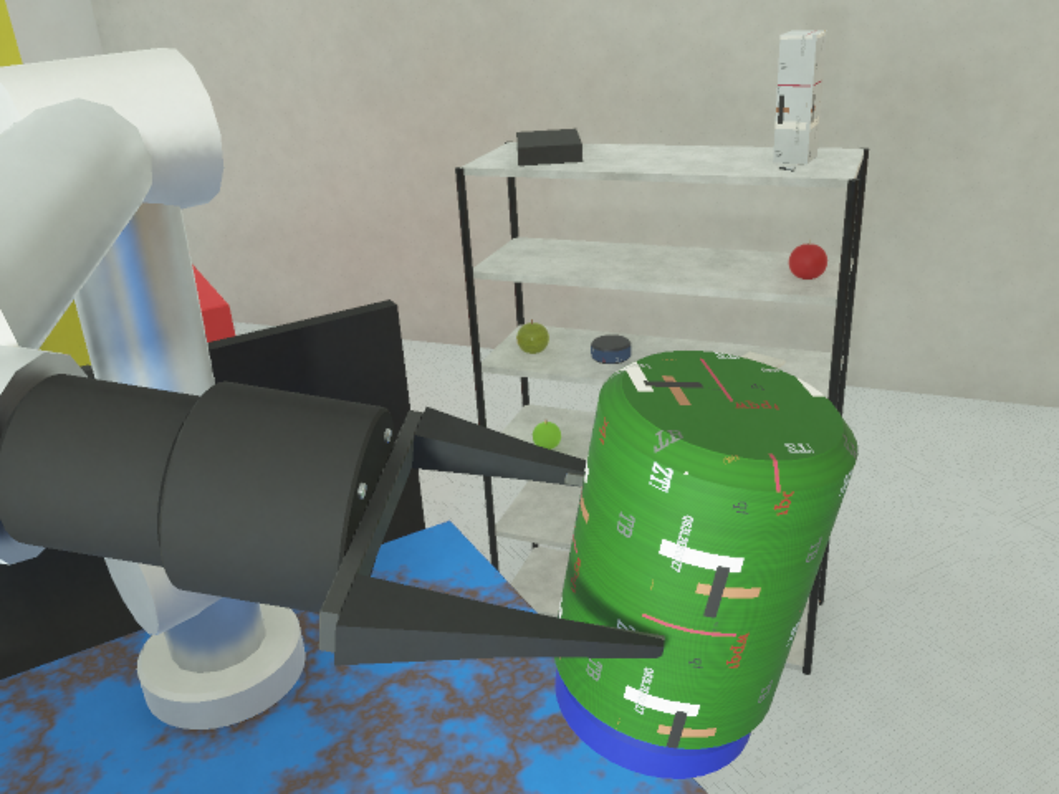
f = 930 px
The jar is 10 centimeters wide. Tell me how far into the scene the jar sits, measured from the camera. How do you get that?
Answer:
Actual span = 10.0 cm (as stated)
Endpoints: (576, 524), (804, 604)
Apparent span = √((804 − 576)² + (604 − 524)²) = 242 px
Distance = focal length × actual span ÷ apparent span = 930 × 10.0 ÷ 242 = 38.4 cm
